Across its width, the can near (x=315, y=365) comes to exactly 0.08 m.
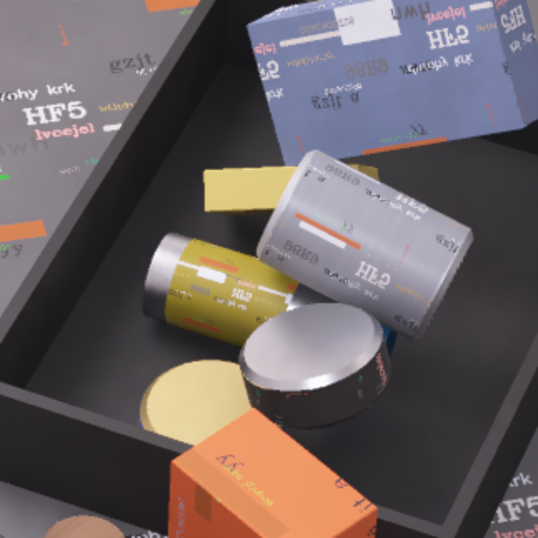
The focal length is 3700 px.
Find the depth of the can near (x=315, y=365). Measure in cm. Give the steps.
Physical size = 8.0 cm (from the question)
Edges: (245, 383), (386, 348)
Size in the image = sqrt((386 - 245)^2 + (383 - 348)^2) = 145 px
Distance from the camera = focal length * physical size / size in the image = 3700 * 8.0 / 145 = 204.1 cm
